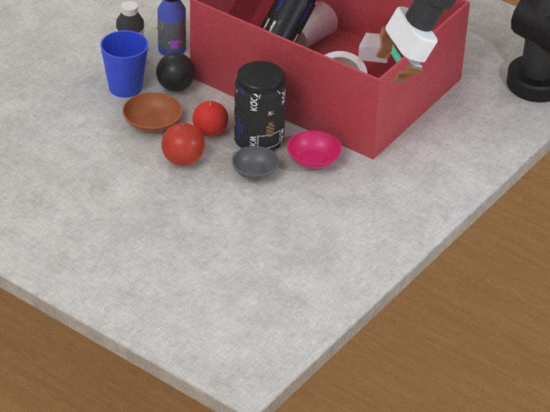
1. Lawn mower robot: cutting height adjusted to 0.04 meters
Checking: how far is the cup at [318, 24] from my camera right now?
about 3.45 meters
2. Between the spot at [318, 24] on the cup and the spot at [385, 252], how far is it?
about 0.59 meters
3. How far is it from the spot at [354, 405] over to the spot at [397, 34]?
about 1.22 meters
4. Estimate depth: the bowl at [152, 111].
about 3.31 meters
